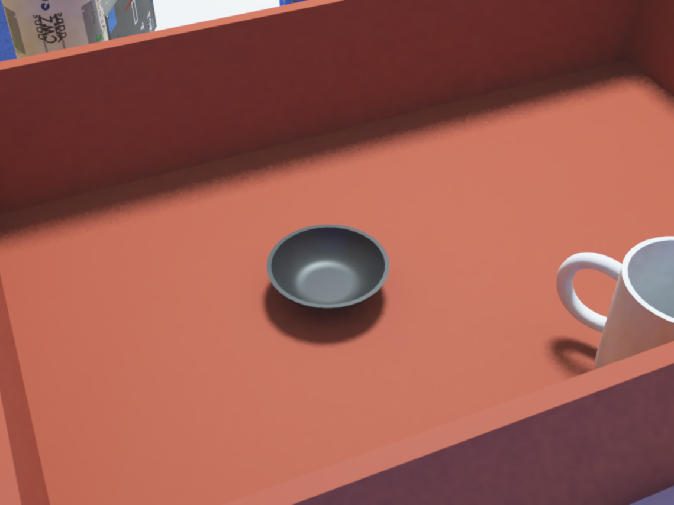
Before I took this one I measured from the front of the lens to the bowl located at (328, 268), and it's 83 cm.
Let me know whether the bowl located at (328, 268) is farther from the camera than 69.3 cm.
yep
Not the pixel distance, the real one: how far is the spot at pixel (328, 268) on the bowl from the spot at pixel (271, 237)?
7.5 cm
